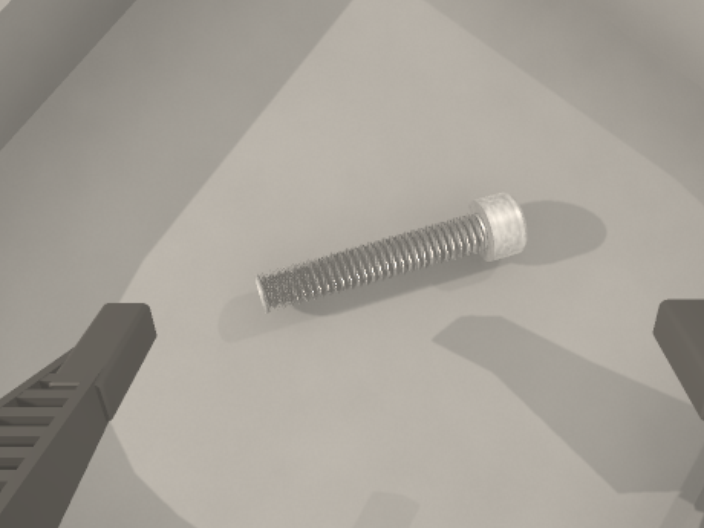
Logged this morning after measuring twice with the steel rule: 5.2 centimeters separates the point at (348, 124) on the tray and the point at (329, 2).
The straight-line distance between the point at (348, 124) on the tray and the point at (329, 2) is 5.2 centimeters.
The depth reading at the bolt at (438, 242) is 22.7 centimeters.
